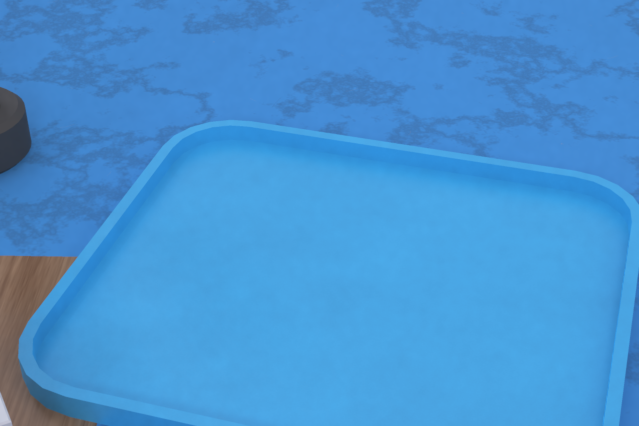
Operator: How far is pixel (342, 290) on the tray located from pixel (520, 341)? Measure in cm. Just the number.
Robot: 10.4
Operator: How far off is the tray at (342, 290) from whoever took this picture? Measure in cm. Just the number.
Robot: 65
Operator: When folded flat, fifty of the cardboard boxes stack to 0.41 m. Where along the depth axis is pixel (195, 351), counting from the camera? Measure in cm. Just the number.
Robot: 61
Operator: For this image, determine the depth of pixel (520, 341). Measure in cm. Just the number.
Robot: 61.4
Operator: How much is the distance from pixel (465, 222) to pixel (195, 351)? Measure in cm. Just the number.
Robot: 19.2
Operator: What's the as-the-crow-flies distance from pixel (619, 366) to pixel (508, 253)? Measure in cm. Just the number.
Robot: 11.6
